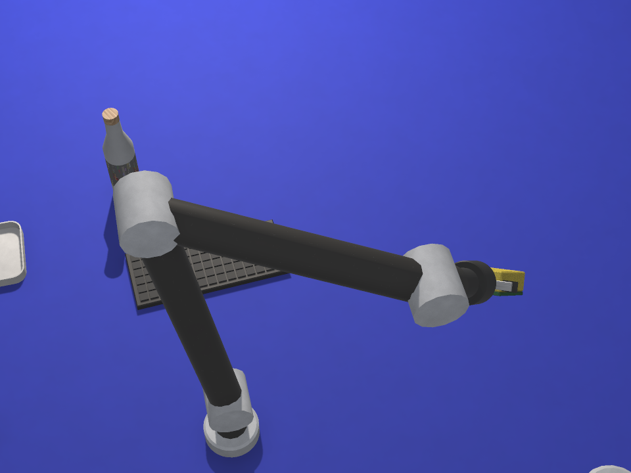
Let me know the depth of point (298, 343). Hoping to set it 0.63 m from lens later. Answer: about 1.86 m
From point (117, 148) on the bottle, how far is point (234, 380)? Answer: about 0.59 m
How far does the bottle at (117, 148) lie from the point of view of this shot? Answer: about 1.94 m
